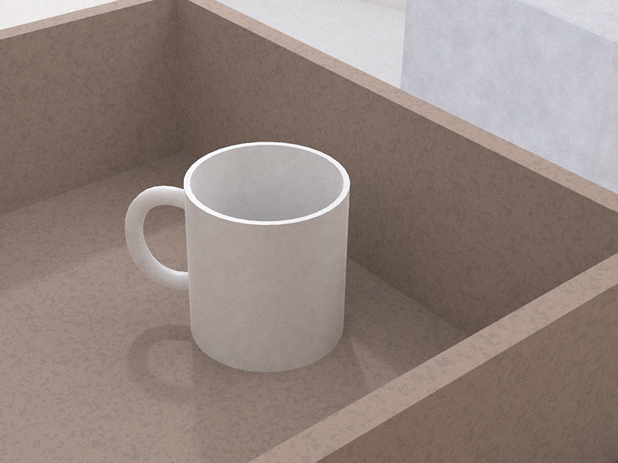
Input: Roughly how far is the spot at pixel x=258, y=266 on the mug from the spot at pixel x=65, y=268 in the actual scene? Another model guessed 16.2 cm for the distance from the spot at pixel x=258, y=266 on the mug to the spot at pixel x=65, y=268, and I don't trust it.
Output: roughly 16.6 cm
